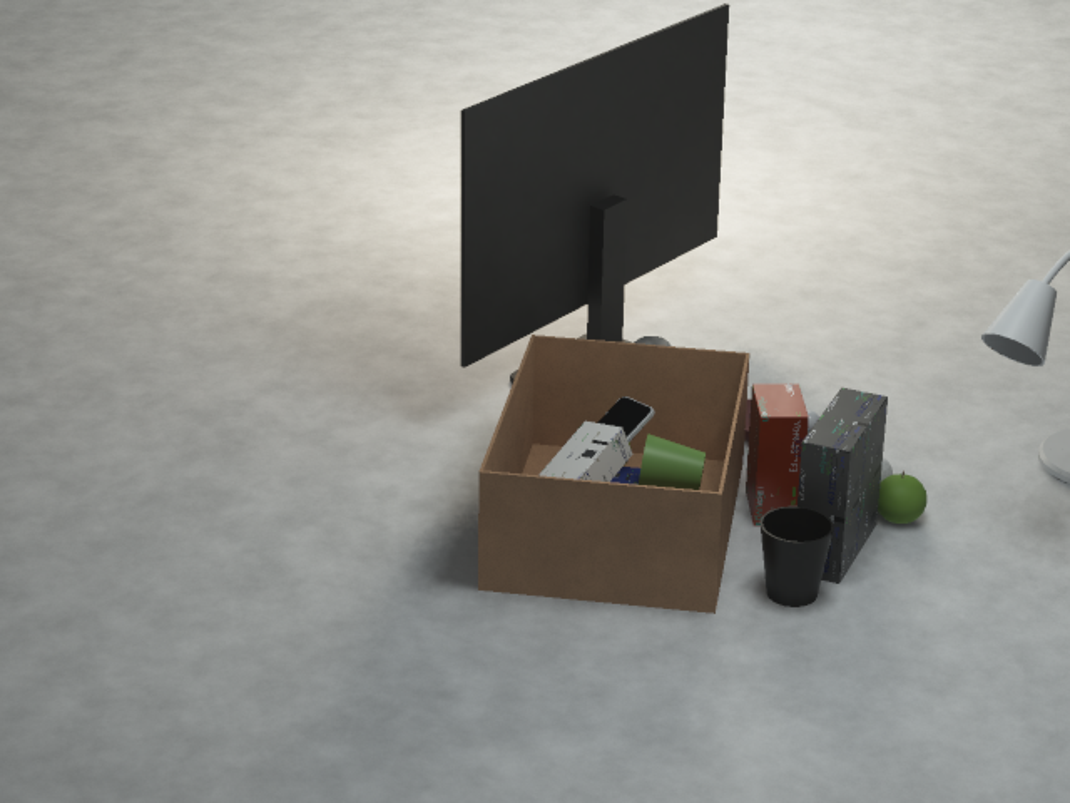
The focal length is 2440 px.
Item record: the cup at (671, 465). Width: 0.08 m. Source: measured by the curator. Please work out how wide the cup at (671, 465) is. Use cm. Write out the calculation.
True span = 8.0 cm (your figure)
So the width is 8.0 cm.
